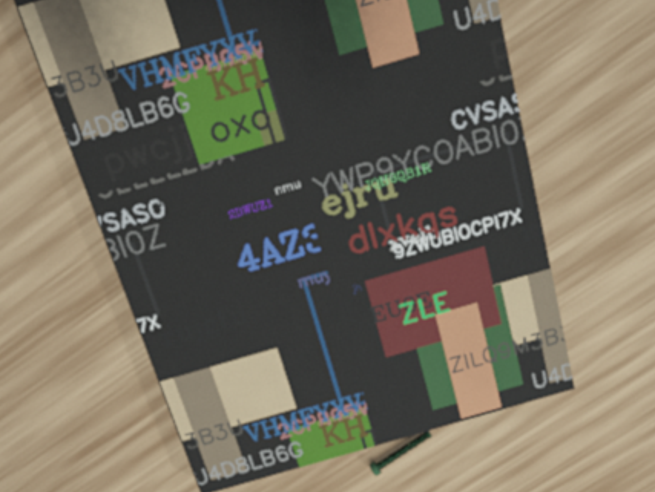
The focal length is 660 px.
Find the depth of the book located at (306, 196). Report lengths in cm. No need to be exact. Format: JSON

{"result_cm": 26}

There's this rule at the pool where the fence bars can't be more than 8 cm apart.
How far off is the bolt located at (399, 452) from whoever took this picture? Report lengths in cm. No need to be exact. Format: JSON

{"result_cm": 30}

